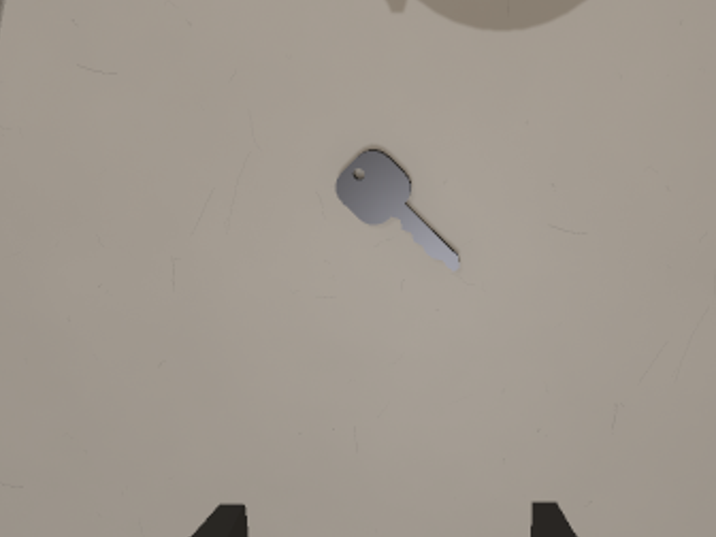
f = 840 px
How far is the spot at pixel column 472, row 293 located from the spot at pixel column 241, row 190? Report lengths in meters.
0.087 m

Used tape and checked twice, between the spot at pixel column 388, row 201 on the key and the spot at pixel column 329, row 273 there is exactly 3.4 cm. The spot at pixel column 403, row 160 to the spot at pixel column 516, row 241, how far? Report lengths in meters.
0.046 m

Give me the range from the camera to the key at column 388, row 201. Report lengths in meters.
0.273 m

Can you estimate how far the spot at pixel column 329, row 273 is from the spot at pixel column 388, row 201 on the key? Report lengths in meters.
0.034 m

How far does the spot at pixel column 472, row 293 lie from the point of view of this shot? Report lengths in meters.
0.282 m

